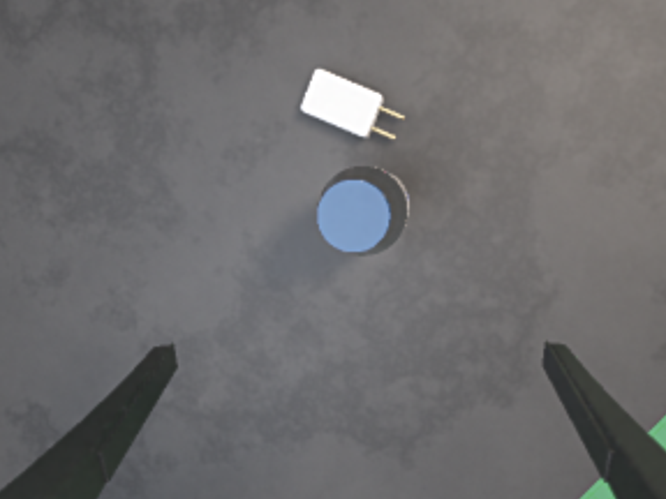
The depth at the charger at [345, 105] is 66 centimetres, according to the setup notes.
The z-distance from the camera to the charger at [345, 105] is 66 centimetres.
